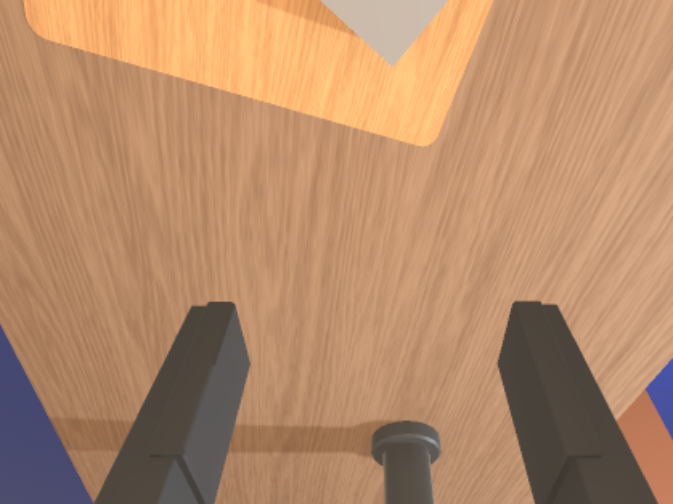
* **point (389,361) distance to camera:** 505 millimetres.
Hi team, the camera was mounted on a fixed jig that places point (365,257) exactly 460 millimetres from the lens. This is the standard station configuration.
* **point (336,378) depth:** 575 millimetres.
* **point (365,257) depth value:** 460 millimetres.
